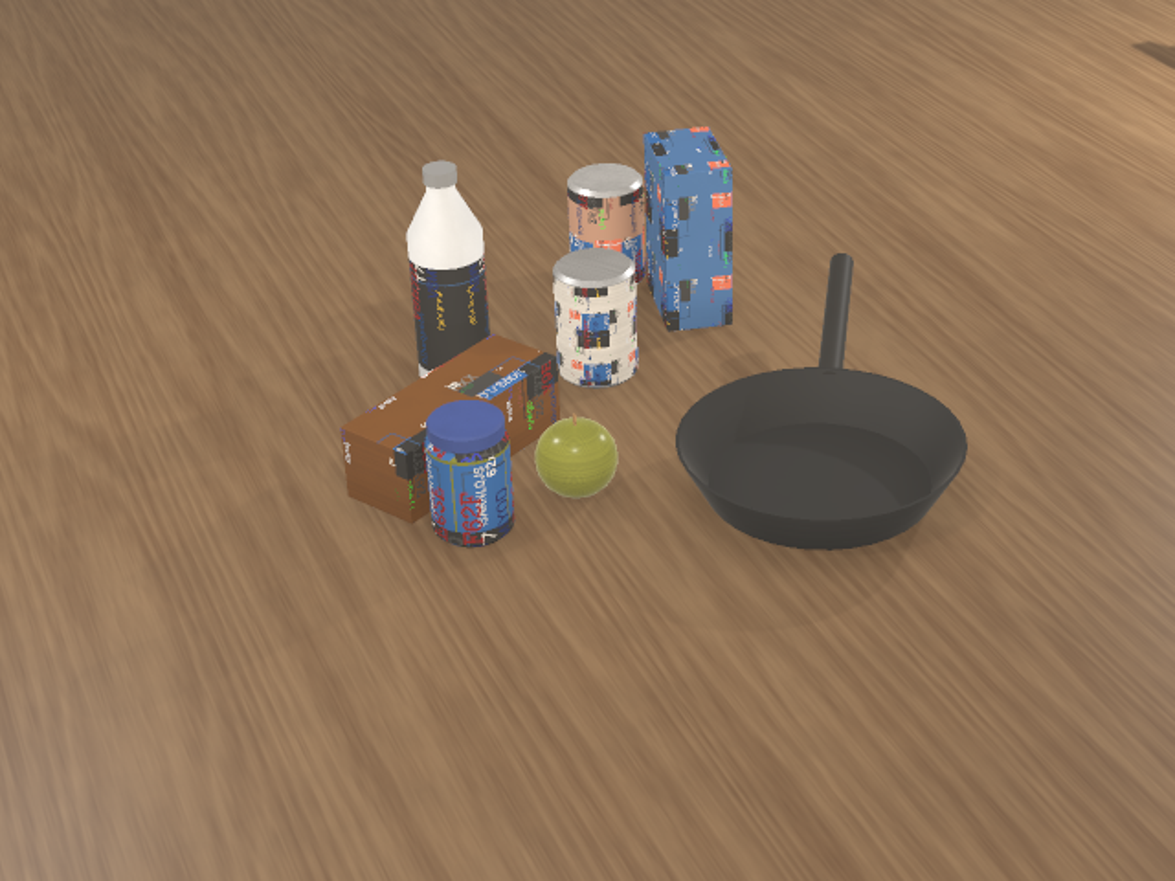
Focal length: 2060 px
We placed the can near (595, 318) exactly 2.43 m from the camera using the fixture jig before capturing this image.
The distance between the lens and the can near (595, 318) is 2.43 m.
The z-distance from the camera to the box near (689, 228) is 2.53 m.
